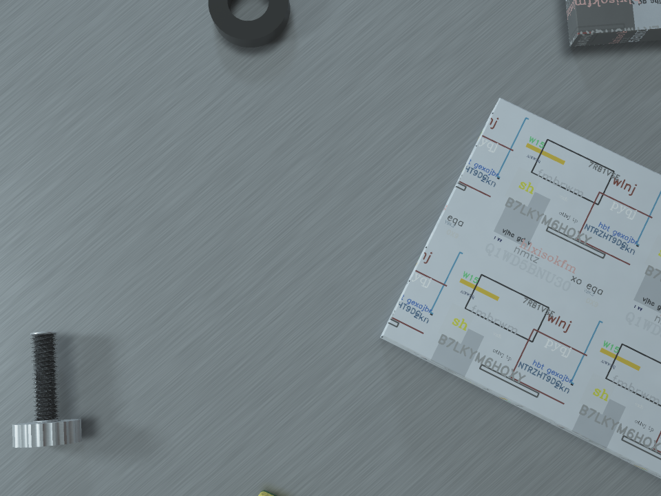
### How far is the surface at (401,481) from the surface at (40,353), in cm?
28

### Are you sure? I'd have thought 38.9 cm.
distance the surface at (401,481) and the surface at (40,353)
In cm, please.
28

